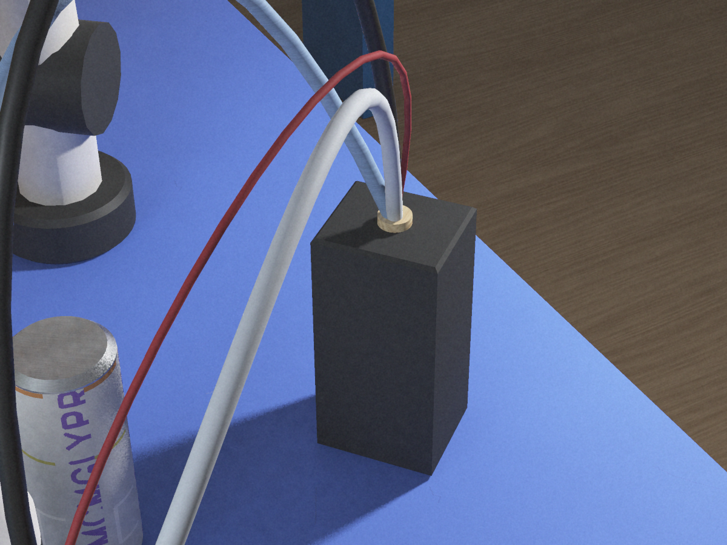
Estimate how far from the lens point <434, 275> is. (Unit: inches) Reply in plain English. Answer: Maybe 29 inches.
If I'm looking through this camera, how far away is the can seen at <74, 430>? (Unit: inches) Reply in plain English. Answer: Depth: 27 inches.
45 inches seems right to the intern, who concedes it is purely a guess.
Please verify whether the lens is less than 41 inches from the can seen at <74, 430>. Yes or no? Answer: yes
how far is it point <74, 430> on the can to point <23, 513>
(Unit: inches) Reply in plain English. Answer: It's about 8 inches.
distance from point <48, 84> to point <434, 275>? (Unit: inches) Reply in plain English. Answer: Approximately 12 inches.
